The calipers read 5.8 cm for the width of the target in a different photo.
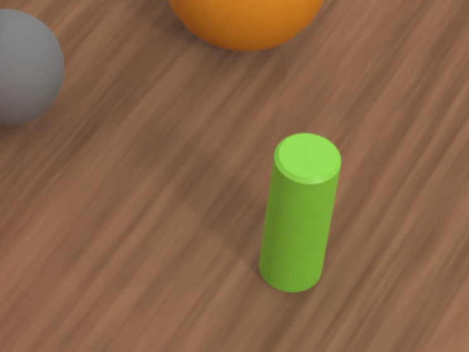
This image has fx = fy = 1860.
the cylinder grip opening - 2 cm.
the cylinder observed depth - 57 cm.
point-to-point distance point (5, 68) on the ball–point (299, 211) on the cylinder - 11 cm.
